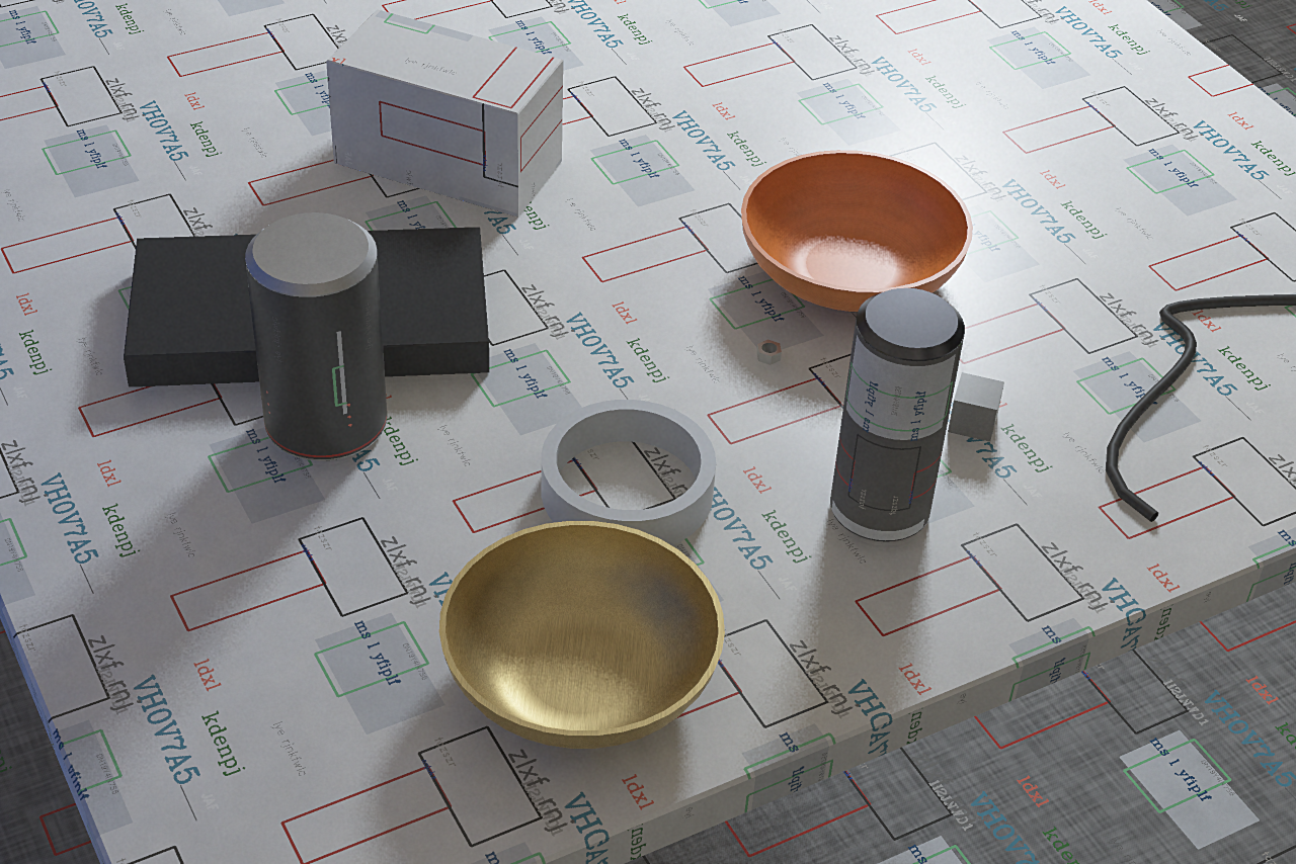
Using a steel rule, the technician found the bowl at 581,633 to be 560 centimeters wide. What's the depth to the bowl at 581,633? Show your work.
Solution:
560 centimeters can't be right, so I'll go by the picture.
True size ≈ 13.5 cm
Edge pixels: (439, 634), (724, 634)
Size in pixels = 724 - 439 = 285 px
Focal length ≈ 2090 px
Distance = focal length · true size / size in pixels = 2090 · 13.5 / 285 = 99.0 cm
